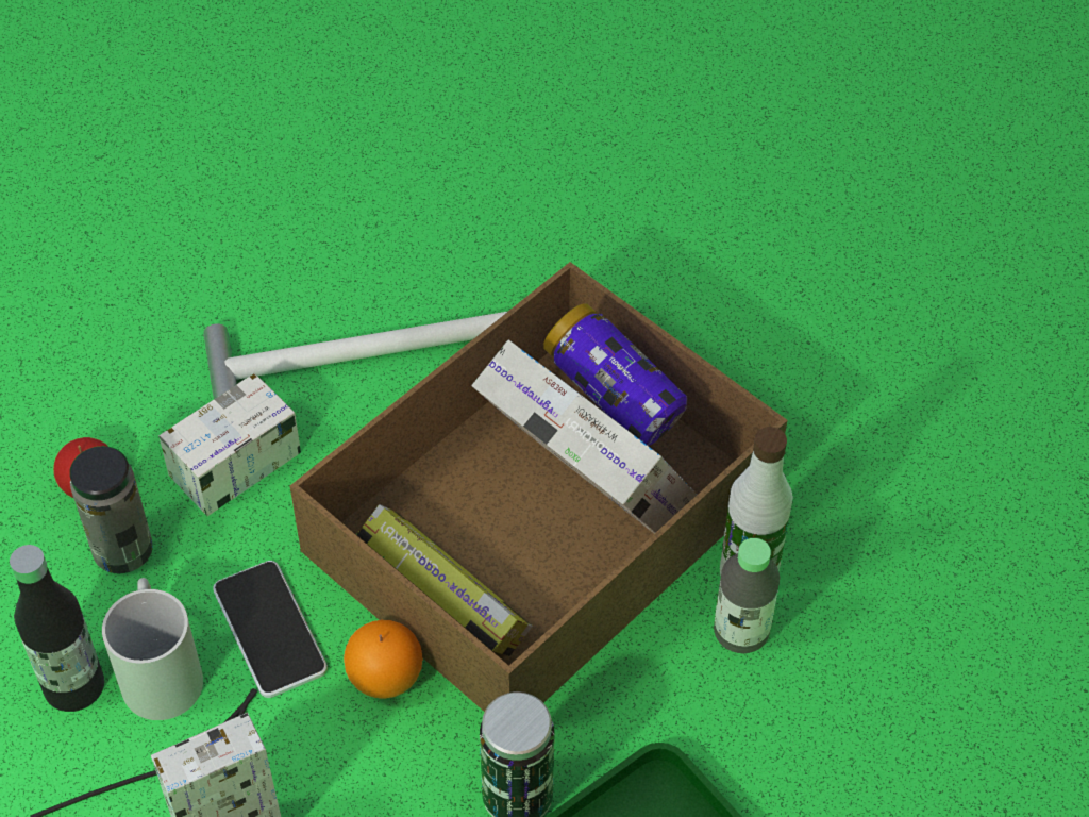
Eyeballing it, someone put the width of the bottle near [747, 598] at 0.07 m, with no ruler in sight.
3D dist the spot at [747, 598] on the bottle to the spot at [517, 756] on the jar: 0.29 m
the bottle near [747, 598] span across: 0.05 m
